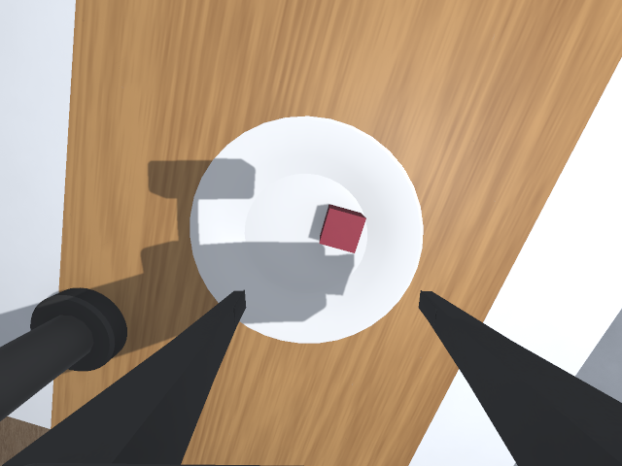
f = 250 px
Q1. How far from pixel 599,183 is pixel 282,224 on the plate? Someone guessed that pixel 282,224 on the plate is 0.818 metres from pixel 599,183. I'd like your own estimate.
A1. 0.28 metres

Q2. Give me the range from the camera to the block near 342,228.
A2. 0.202 metres

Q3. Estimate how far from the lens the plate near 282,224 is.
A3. 0.235 metres

